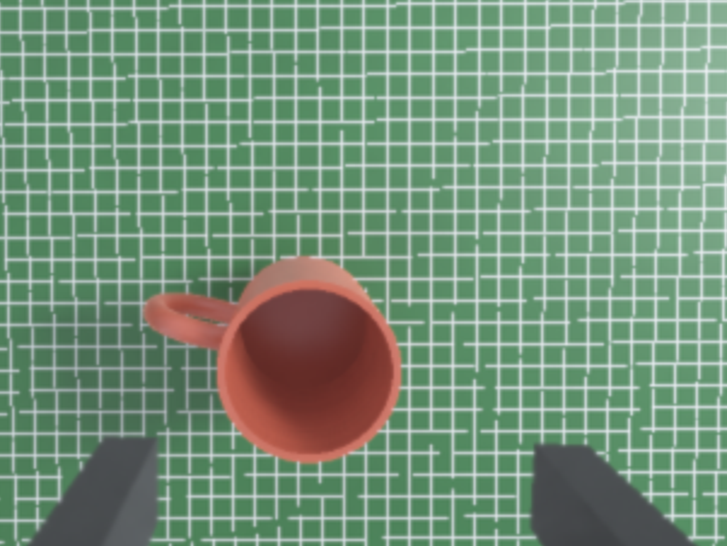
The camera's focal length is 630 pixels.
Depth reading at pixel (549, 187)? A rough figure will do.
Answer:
32 centimetres
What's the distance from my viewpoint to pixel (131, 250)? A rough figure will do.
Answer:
30 centimetres
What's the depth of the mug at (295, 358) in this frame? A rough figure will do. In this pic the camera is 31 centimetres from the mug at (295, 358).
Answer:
31 centimetres
